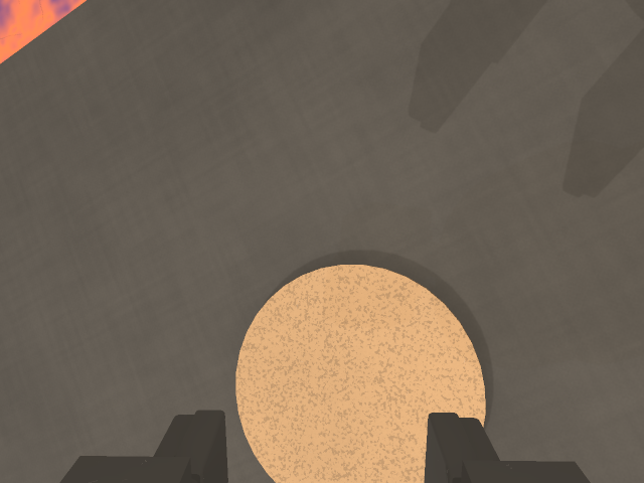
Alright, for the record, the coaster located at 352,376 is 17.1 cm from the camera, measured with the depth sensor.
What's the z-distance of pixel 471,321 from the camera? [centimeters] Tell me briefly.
16.5 cm from the camera.

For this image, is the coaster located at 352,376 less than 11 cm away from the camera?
No

